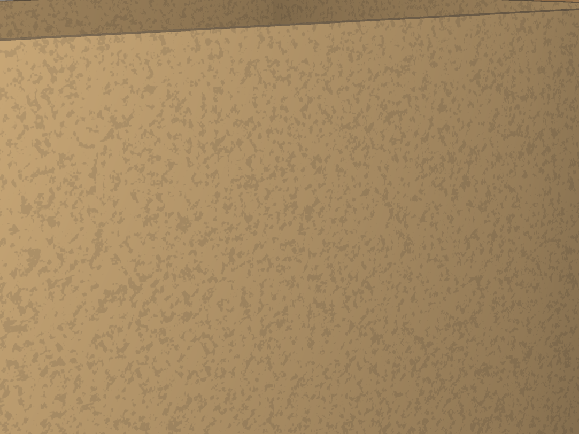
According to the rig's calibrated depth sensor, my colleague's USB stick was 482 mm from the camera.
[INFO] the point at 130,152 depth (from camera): 324 mm
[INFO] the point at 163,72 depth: 327 mm
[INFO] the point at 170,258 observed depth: 336 mm
